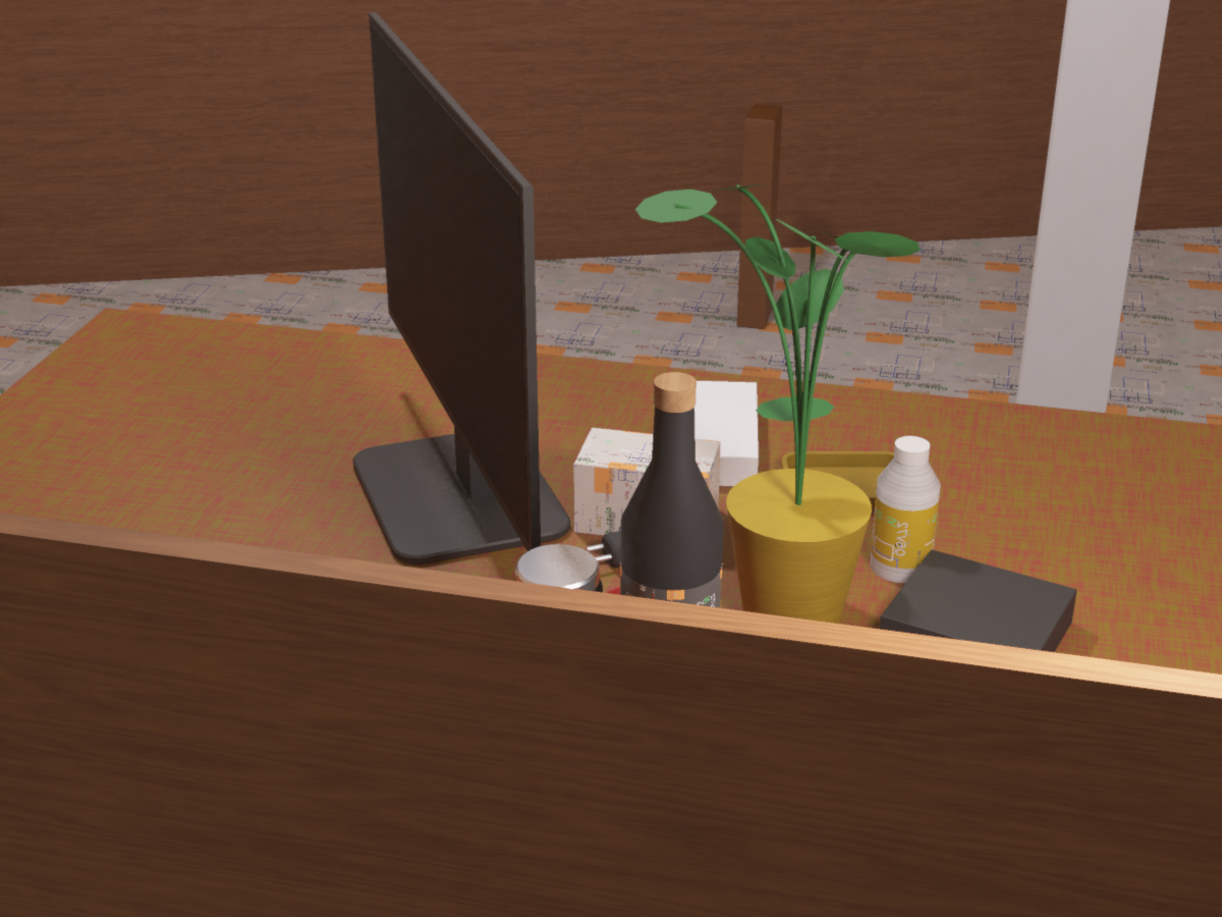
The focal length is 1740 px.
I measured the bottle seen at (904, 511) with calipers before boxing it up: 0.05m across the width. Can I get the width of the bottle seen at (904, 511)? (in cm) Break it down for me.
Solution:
True span = 5.0 cm (as stated)
There's nothing to calculate: the width is 5.0 cm.
